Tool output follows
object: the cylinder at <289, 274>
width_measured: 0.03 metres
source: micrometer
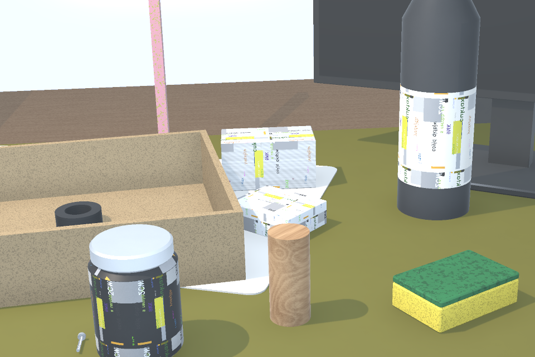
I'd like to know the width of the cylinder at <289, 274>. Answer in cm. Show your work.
Physical span = 3.0 cm (your figure)
Answer: 3.0 cm
